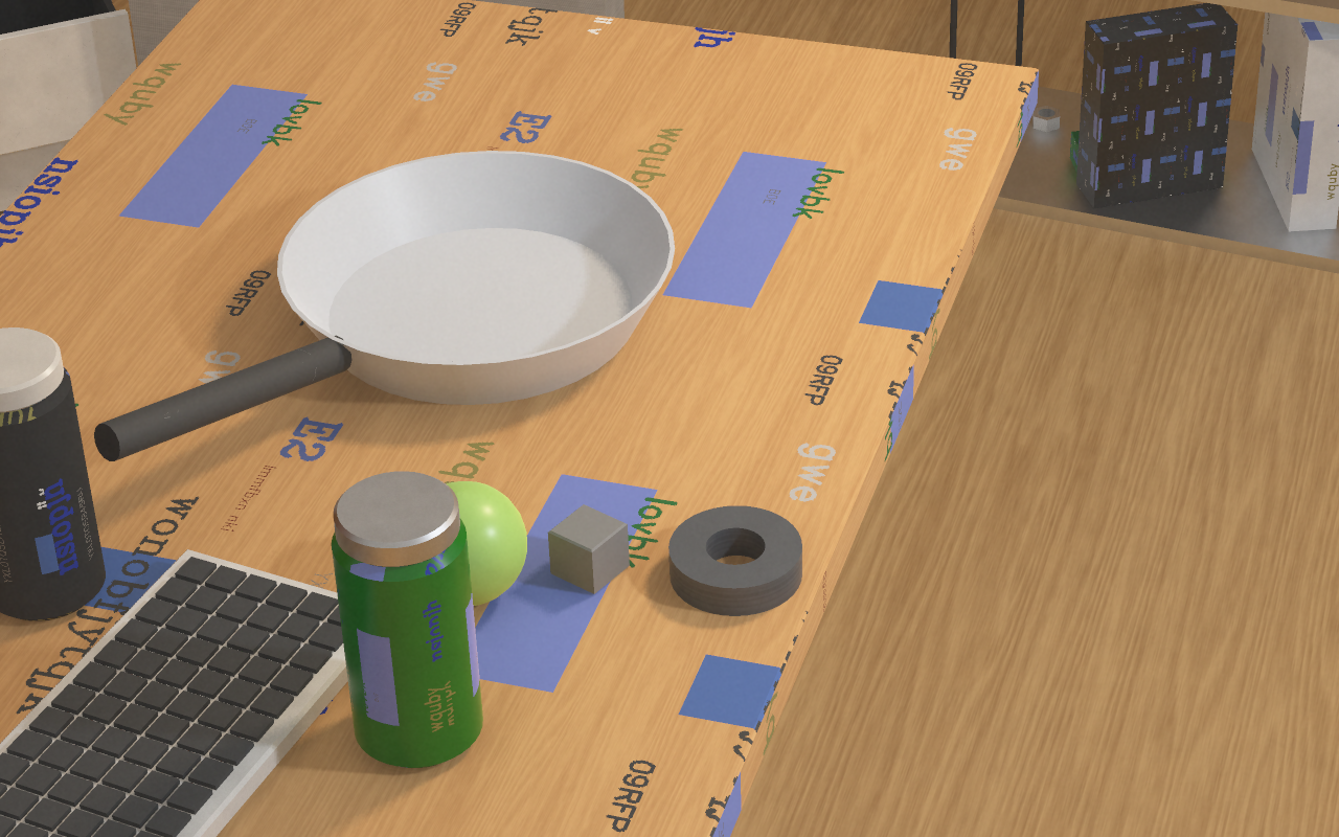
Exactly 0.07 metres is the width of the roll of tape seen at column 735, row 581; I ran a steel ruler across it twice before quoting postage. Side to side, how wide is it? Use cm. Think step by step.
Physical span: about 7.0 cm (given)
So the width is 7.0 cm.
